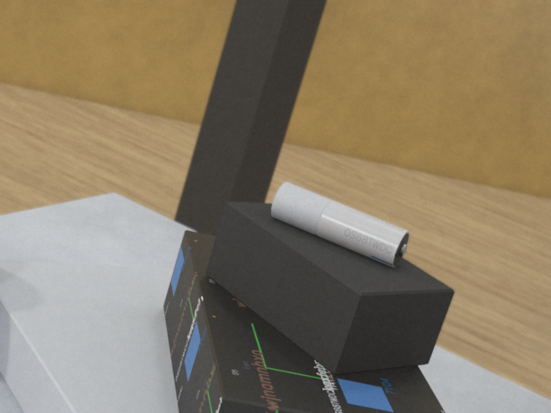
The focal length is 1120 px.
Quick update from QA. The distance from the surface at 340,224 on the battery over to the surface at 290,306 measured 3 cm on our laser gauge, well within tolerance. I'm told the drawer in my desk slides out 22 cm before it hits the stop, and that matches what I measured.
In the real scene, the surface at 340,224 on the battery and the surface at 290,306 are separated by 3 cm, point to point.
